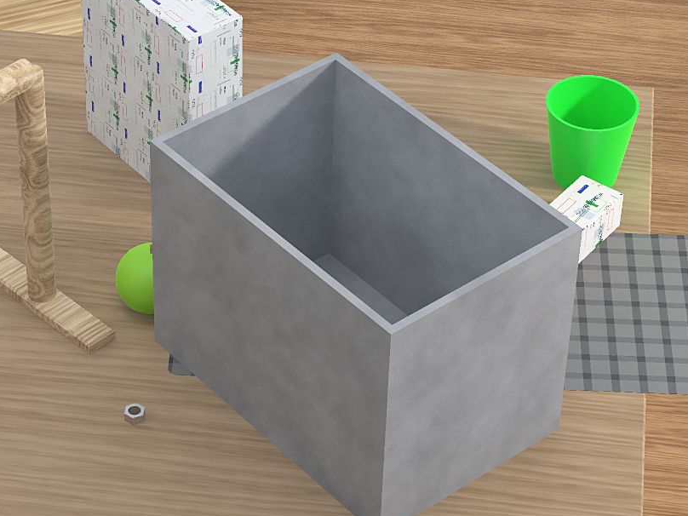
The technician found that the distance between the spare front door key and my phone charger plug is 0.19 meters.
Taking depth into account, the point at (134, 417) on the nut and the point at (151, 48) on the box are 0.35 meters apart.
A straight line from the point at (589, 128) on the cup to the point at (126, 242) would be 0.46 meters long.
